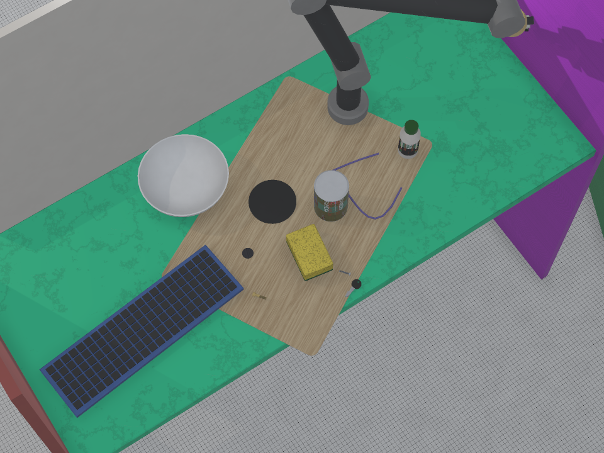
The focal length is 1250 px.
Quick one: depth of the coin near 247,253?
8.8 feet
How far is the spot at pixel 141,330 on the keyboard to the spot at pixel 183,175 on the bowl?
1.2 feet
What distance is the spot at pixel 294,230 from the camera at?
8.9 feet
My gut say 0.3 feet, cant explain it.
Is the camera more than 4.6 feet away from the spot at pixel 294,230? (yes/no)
yes
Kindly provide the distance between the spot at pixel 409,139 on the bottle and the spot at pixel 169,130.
2.5 feet
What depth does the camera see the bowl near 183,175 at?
9 feet
